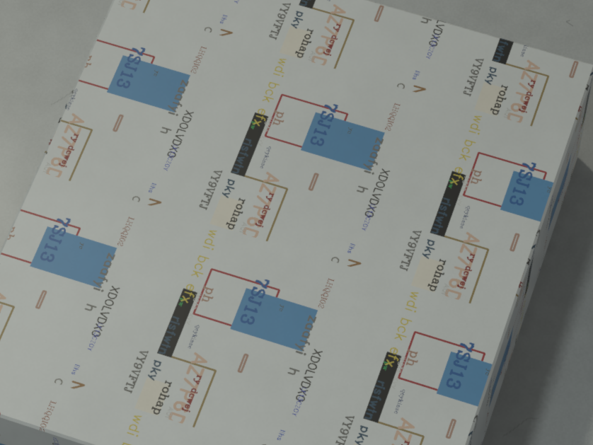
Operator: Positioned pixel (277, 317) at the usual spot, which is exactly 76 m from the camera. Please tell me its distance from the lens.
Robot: About 76 cm, going by the photo. Is 76 m a typo?
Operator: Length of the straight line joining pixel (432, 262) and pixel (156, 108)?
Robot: 10.5 cm.
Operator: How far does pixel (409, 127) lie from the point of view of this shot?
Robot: 79.1 cm.
